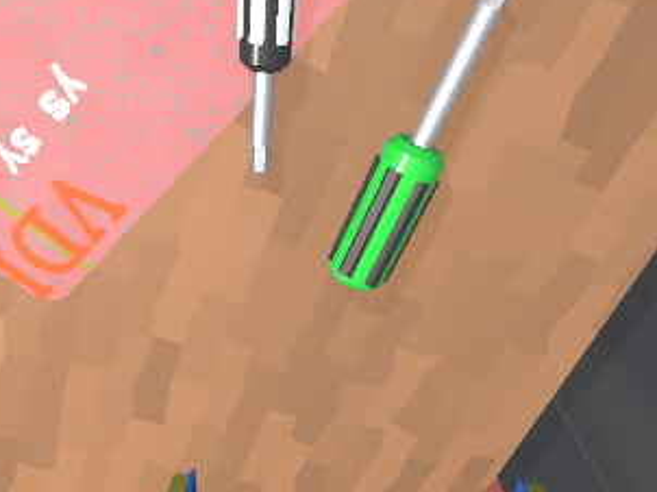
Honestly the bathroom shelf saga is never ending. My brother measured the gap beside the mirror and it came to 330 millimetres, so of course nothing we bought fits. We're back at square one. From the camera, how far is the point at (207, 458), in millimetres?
Roughly 332 millimetres from the viewpoint.
